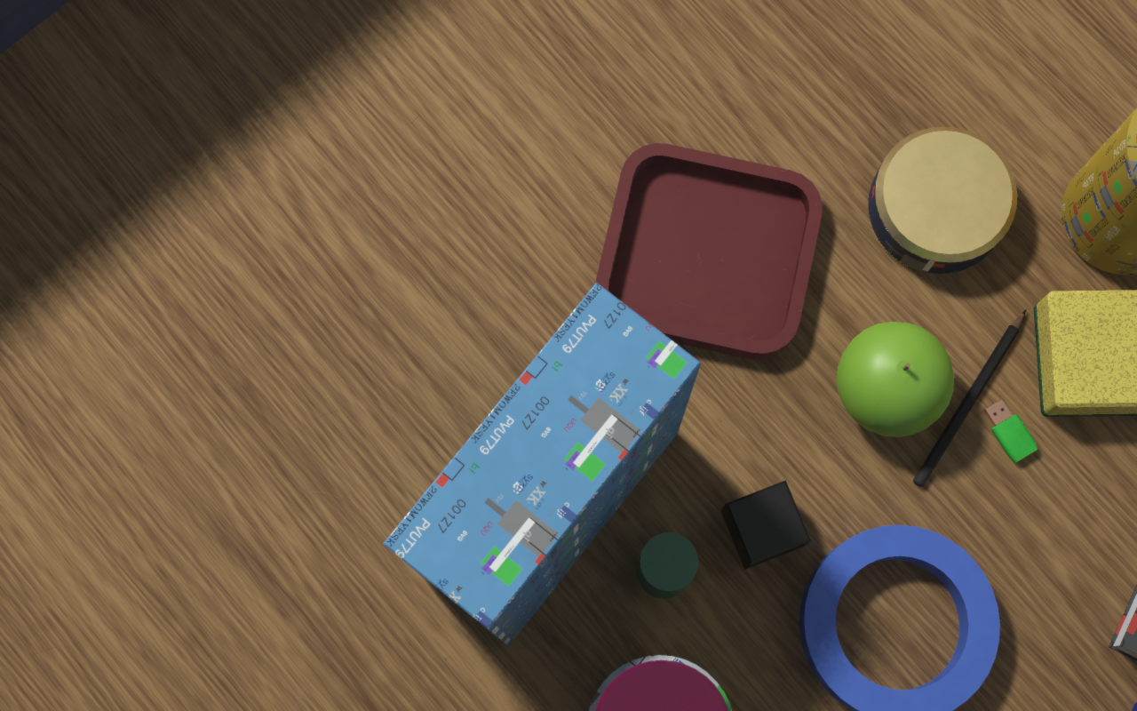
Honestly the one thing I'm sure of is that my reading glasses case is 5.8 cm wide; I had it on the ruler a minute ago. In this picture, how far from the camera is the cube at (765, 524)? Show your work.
Real span ≈ 4.1 cm
Edge pixels: (732, 537), (798, 511)
Span in the image = √((798 - 732)² + (537 - 511)²) = 71 px
Focal length ≈ 1680 px
Distance = focal length · real span / span in the image = 1680 · 4.1 / 71 = 97.0 cm
